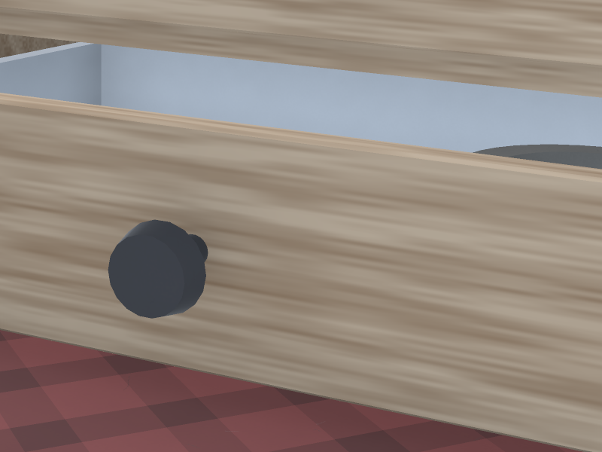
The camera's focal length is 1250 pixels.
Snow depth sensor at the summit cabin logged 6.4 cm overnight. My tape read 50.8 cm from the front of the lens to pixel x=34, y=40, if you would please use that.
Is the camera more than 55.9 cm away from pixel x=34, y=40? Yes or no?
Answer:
no
